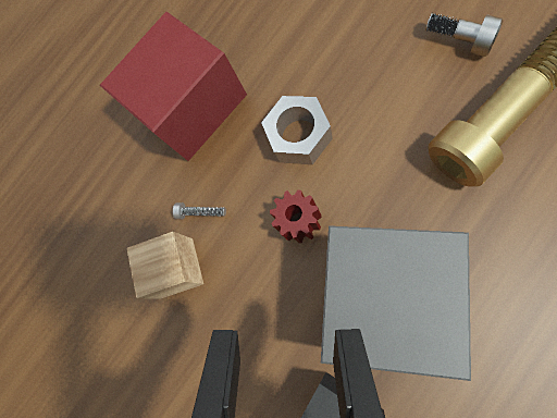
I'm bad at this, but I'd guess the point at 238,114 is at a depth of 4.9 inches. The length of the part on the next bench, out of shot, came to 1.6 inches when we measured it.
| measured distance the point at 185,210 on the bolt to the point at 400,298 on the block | 5 inches. |
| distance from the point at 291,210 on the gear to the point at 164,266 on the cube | 2.7 inches. |
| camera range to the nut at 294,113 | 8.8 inches. |
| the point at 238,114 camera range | 9.5 inches. |
